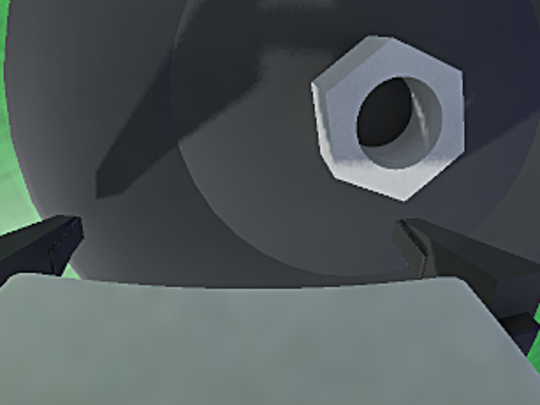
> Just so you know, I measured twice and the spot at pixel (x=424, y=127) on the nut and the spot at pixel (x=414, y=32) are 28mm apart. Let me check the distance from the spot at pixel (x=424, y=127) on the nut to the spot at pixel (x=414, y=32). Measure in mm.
28
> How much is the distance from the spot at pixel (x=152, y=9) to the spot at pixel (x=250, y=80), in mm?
34
